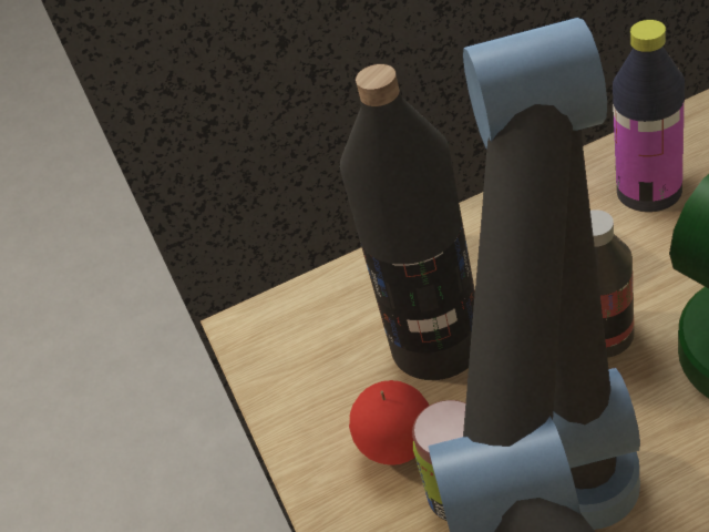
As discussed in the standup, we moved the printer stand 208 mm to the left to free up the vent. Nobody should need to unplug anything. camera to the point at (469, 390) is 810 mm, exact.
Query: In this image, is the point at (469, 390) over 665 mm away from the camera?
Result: Yep.
